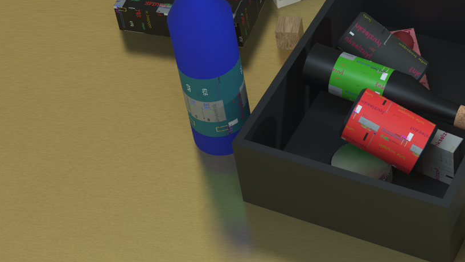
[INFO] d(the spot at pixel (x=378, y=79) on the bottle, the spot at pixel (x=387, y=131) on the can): 0.1 m
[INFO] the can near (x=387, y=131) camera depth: 1.7 m
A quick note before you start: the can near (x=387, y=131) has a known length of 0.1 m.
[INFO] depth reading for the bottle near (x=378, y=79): 1.6 m
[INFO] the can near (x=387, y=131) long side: 0.1 m
